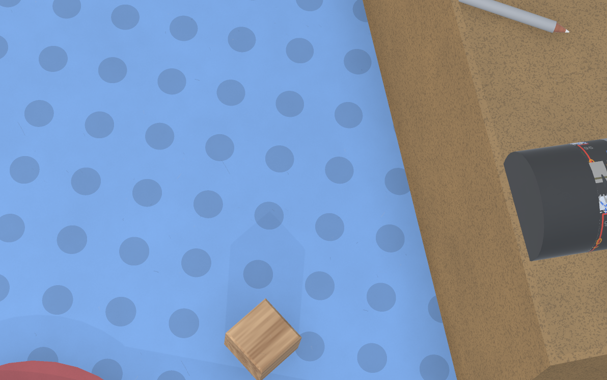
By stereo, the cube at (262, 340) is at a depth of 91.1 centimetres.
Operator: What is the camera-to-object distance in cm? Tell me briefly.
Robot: The cube at (262, 340) is at a depth of 91.1 centimetres.
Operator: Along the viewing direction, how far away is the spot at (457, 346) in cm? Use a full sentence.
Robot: The range from the camera to the spot at (457, 346) is 93.4 centimetres.
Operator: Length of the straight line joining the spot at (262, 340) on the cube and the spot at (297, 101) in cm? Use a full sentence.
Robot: A straight line from the spot at (262, 340) on the cube to the spot at (297, 101) would be 20.1 centimetres long.
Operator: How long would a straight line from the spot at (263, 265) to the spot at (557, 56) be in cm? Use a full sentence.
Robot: As the crow flies, the spot at (263, 265) to the spot at (557, 56) is 29 centimetres.
